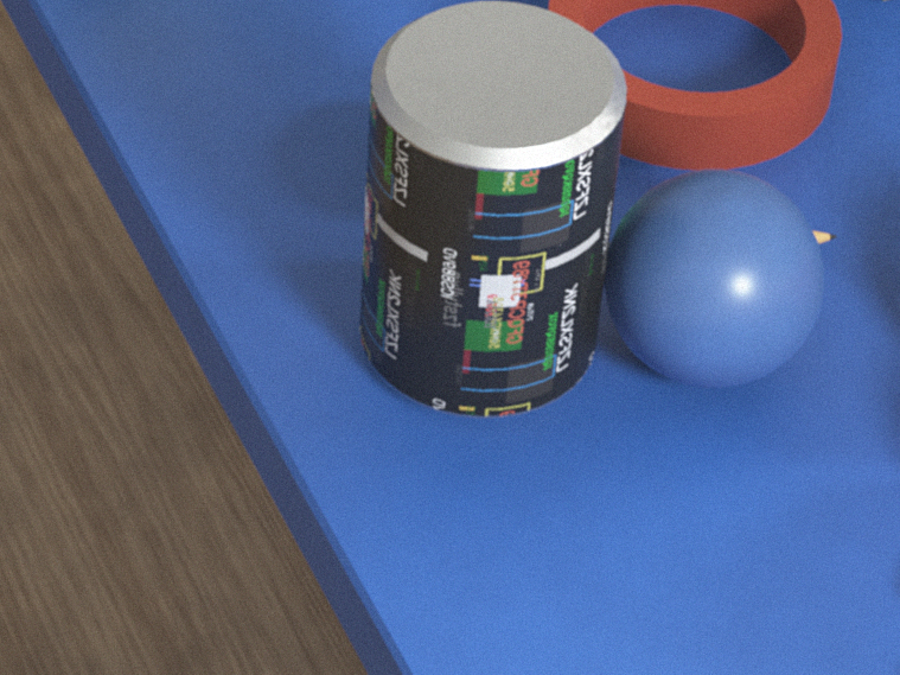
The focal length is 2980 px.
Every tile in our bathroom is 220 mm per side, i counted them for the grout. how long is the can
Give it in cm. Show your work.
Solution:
Depth ≈ 89.4 cm
Endpoints: (466, 416), (507, 2)
Apparent span = √((507 - 466)² + (416 - 2)²) = 416 px
Physical span = depth × apparent span / focal length = 89.4 × 416 / 2980 = 12.5 cm
